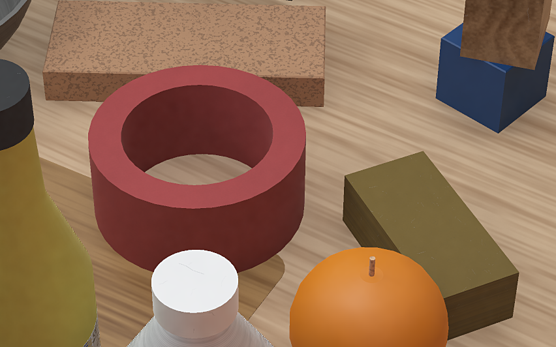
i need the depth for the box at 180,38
36 in
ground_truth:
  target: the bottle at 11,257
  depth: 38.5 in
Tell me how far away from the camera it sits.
38.5 in
